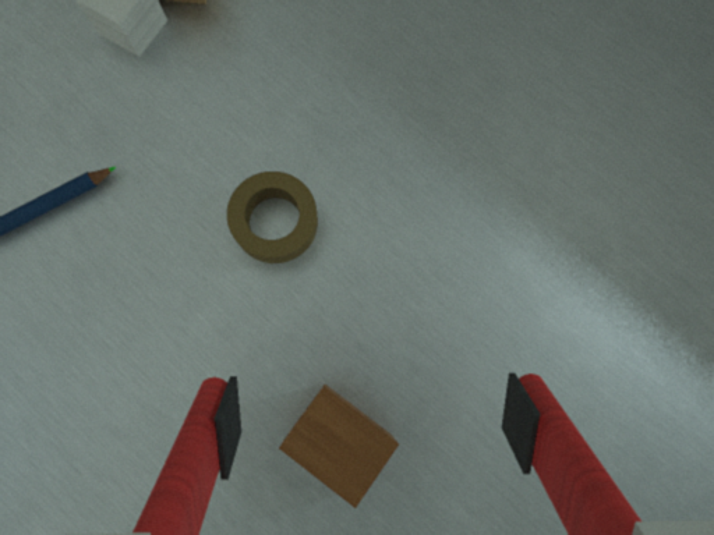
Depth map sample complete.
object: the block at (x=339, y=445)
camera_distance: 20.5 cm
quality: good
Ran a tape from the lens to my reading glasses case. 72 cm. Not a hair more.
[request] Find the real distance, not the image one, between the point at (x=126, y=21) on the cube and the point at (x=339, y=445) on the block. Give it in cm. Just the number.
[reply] 22.8
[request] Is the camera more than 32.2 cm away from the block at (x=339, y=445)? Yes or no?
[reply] no
